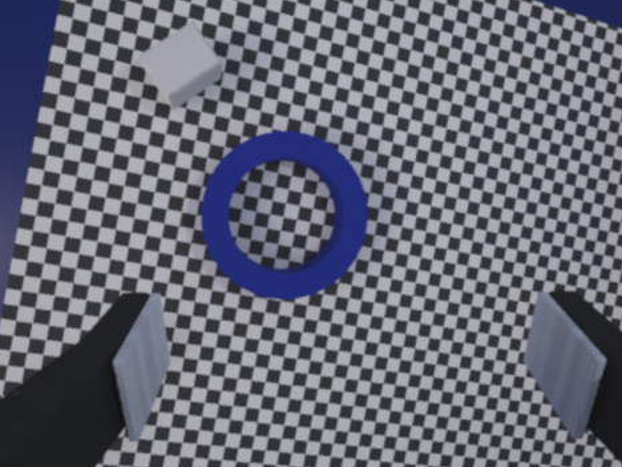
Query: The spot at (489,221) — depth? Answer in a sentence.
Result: It's about 14.5 in away.
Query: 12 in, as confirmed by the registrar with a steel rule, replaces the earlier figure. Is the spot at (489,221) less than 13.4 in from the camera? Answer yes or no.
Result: yes
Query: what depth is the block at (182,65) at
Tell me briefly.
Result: Depth: 9.1 in.
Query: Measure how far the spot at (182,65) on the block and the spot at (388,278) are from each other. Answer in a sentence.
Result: It comes to 6.6 in.
